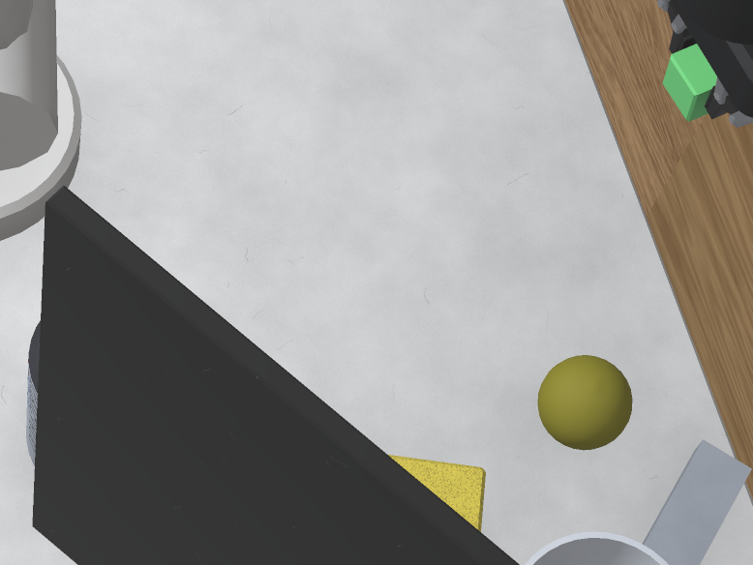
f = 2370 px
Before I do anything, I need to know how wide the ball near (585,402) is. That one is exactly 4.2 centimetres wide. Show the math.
Real span ≈ 4.2 cm (as stated)
No estimate is needed, so the answer is 4.2 cm.
